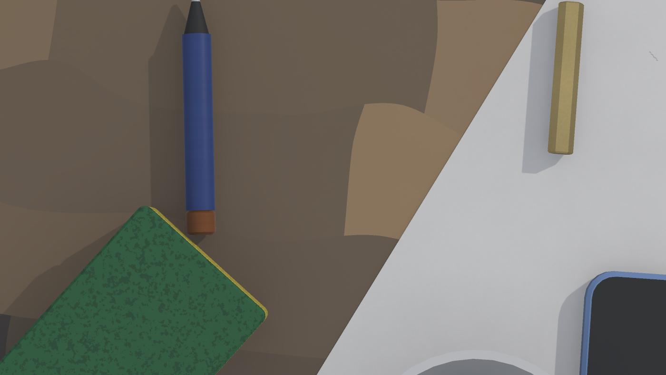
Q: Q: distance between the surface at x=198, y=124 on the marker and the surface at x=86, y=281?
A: ~7.2 cm.
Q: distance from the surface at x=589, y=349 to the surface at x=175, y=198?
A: ~16.6 cm.
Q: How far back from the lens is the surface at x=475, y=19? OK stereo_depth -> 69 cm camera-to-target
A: 69 cm.
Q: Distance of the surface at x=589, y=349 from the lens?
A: ~67.7 cm.
